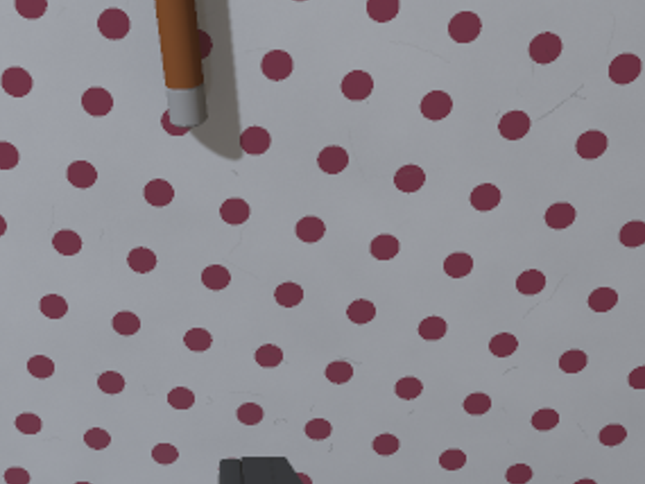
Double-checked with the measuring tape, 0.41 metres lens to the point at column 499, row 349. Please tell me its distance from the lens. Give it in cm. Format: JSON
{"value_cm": 41}
